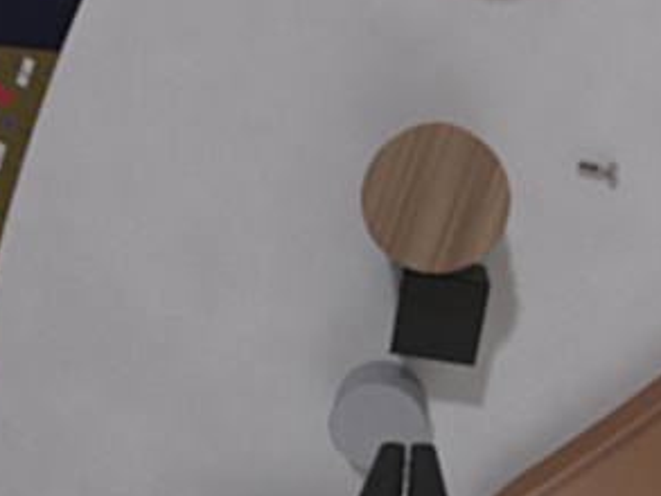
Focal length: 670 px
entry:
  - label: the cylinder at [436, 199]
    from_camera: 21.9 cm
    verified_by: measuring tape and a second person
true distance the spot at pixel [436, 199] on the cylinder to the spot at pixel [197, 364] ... 15.2 cm
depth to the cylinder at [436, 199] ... 21.9 cm
